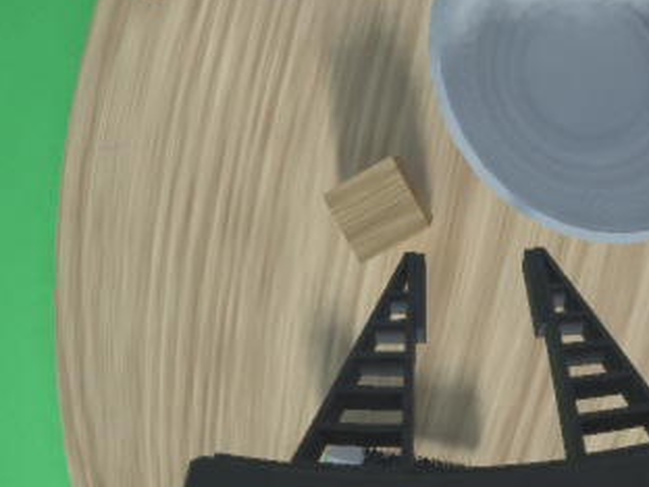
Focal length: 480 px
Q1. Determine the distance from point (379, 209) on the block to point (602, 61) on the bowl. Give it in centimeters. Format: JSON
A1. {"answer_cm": 9.6}

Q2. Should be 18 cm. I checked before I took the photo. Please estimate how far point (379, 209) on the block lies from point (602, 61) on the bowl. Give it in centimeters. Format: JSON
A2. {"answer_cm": 18}

